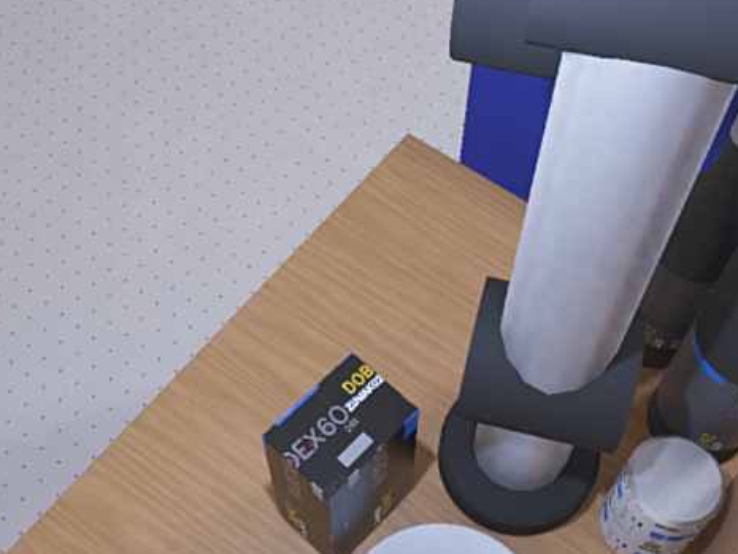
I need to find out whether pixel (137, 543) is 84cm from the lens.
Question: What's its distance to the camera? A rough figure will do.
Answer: Approx. 83cm.

